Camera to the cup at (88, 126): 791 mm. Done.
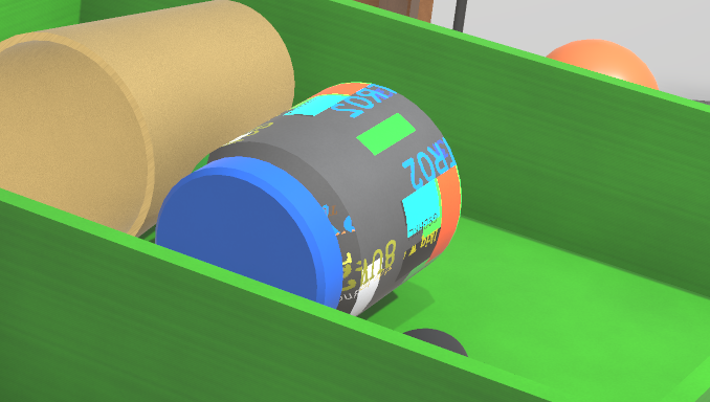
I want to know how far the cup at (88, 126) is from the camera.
791 mm
